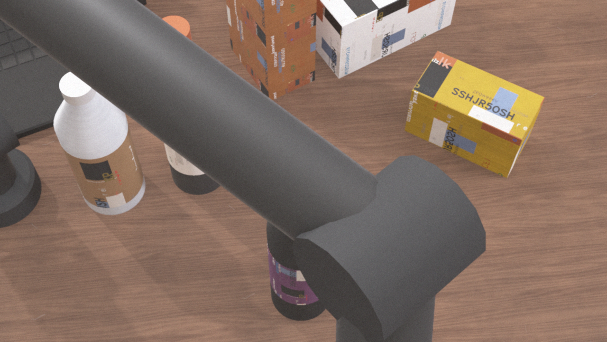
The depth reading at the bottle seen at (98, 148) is 31.1 in.
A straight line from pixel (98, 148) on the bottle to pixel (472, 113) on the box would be 14.8 in long.
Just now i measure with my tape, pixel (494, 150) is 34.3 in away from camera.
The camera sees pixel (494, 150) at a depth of 34.3 in.
